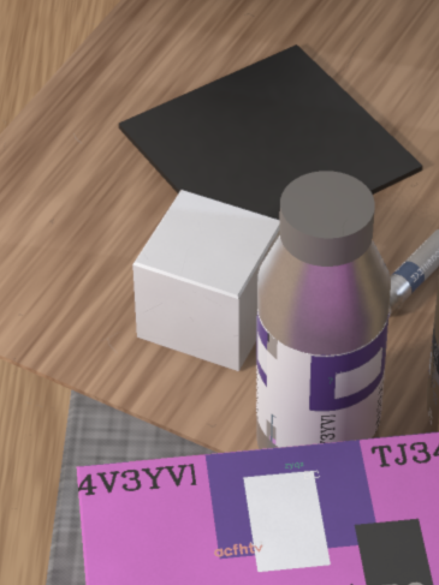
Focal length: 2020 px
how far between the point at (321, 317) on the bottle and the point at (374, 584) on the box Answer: ~0.092 m.
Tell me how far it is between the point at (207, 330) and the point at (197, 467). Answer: ~0.112 m.
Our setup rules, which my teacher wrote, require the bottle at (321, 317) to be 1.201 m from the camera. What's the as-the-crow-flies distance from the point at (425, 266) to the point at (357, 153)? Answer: ~0.072 m.
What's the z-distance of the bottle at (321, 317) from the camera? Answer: ~0.651 m.
